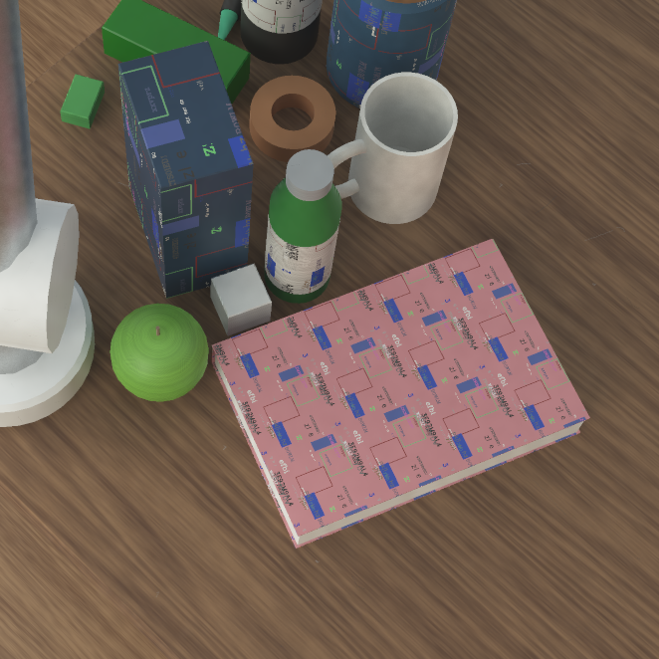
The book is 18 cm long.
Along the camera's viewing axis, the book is 85.3 cm out.
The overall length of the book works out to 18 cm.
